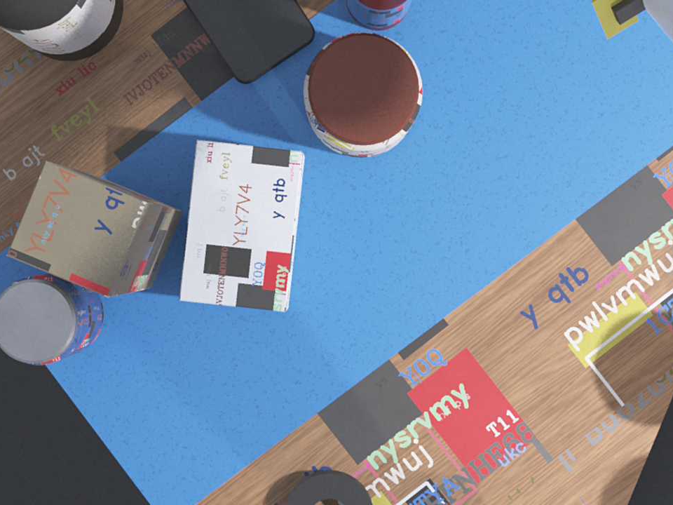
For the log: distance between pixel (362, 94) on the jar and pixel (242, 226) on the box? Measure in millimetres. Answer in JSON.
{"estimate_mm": 134}
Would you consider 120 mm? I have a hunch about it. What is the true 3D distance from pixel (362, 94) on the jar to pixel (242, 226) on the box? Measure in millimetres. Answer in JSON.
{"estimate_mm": 134}
